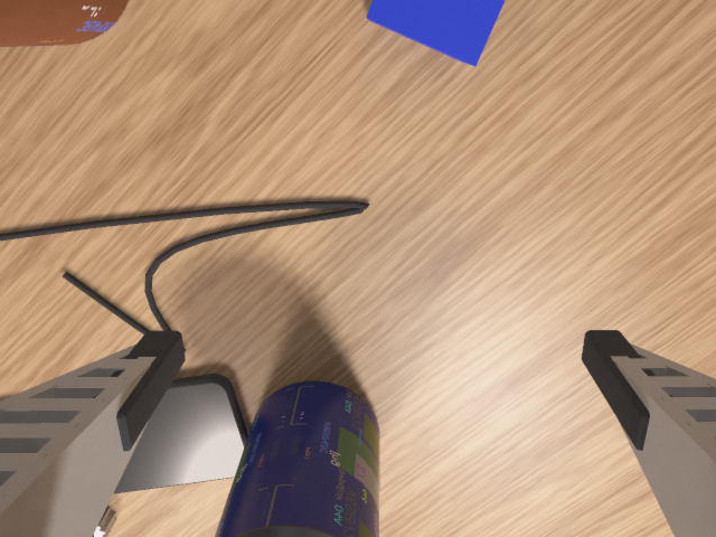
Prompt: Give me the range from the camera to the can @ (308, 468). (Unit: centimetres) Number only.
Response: 25.5

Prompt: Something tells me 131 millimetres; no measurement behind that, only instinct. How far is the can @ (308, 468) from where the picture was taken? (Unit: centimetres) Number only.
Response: 25.5

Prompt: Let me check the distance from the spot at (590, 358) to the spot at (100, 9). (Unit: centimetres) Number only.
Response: 22.6

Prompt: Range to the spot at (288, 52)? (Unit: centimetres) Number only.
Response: 25.8

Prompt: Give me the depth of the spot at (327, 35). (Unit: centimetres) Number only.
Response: 25.5

